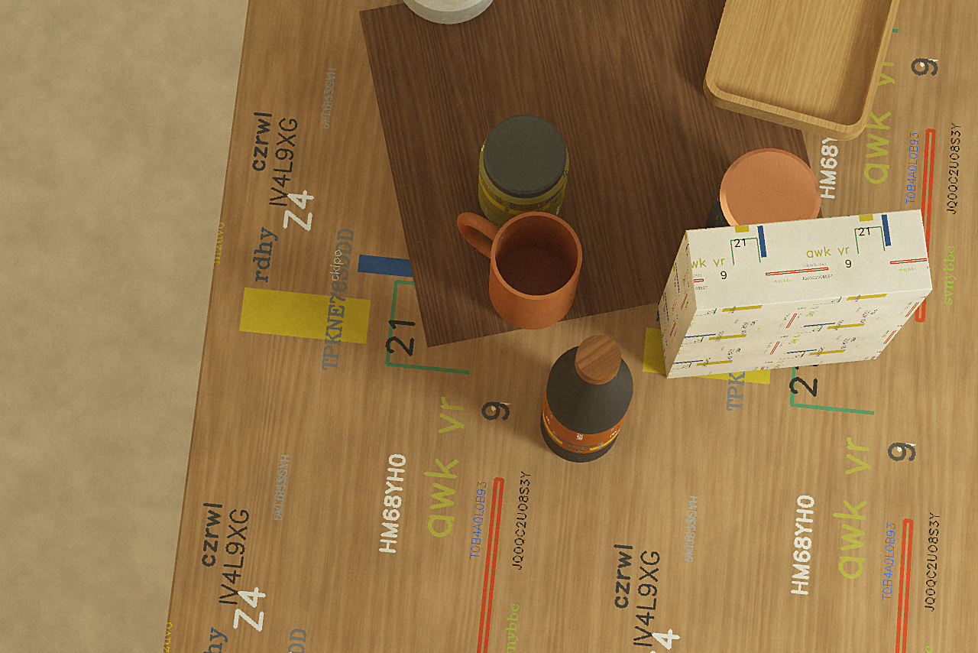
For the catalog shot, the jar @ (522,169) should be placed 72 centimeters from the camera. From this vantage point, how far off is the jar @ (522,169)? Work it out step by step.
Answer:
Actual span ≈ 6.6 cm
Opposite edges: (479, 171), (568, 171)
Span in pixels = 568 − 479 = 89 px
Focal length ≈ 2340 px
Depth = focal length × actual span ÷ span in pixels = 2340 × 6.6 ÷ 89 = 173.5 cm
